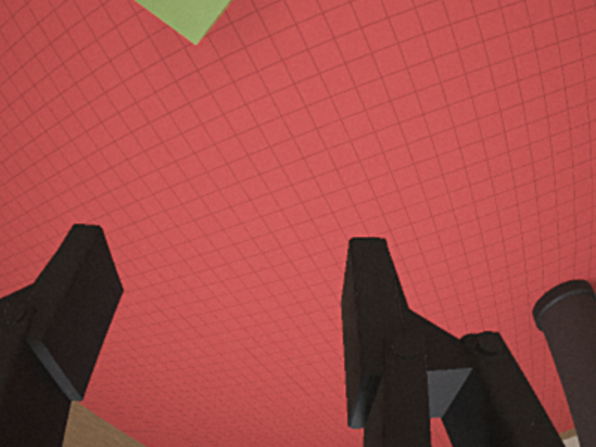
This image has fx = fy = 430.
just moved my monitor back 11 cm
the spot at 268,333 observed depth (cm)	53
